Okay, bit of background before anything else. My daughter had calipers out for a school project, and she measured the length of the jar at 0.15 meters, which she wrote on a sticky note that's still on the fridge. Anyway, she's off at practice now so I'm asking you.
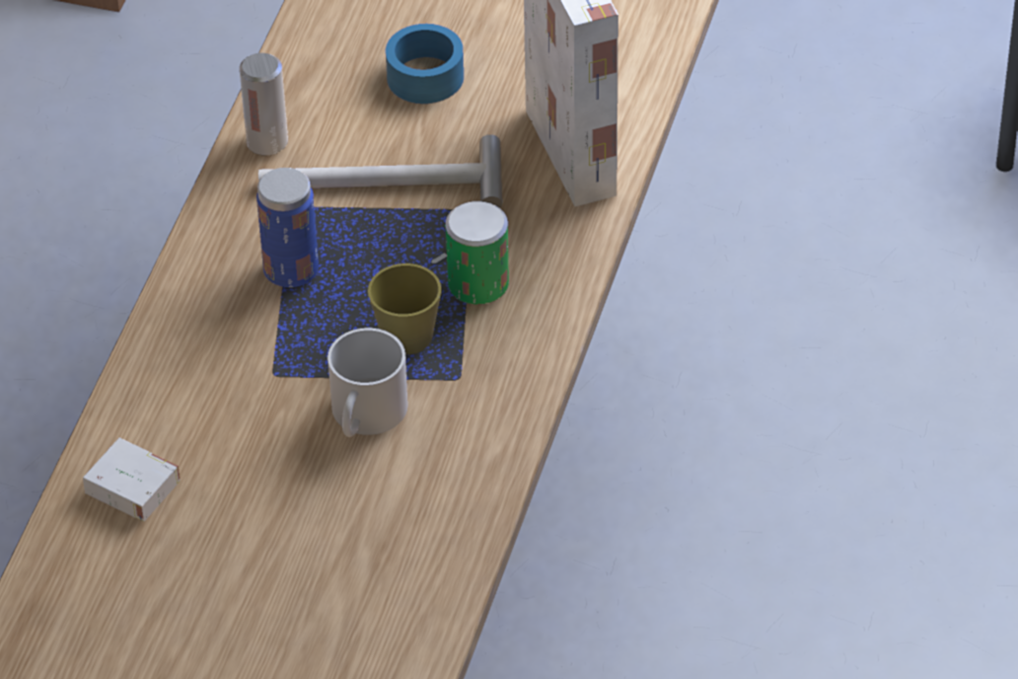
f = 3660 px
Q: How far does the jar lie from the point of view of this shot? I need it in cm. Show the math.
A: Physical size ≈ 15.0 cm, as given
Endpoints: (282, 167), (292, 287)
Size in the image = √((292 - 282)² + (287 - 167)²) = 120 px
Depth = focal length · physical size / size in the image = 3660 · 15.0 / 120 = 457.5 cm
